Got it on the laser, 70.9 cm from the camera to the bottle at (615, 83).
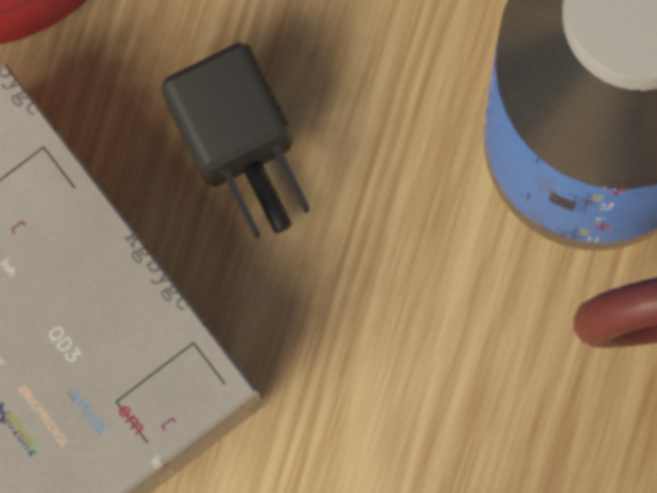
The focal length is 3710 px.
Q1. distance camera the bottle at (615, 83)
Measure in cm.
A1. 70.9 cm

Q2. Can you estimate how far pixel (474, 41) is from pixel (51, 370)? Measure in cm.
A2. 13.1 cm

